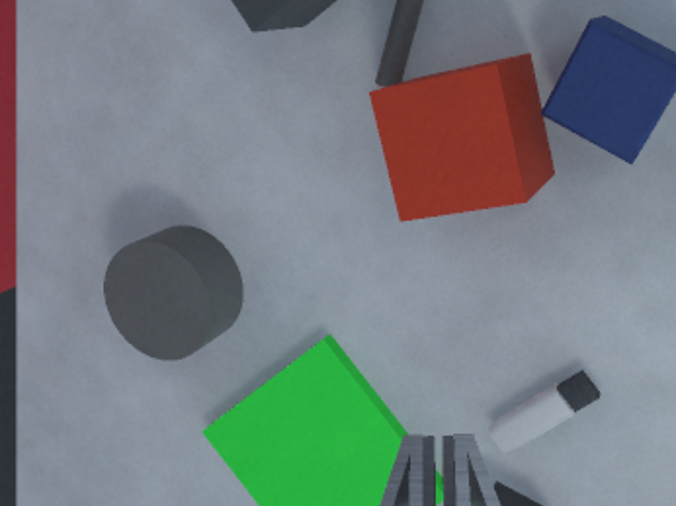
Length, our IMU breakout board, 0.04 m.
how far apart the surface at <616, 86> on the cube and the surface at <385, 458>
Roughly 0.193 m.
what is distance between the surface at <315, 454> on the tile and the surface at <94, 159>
I get 0.167 m.
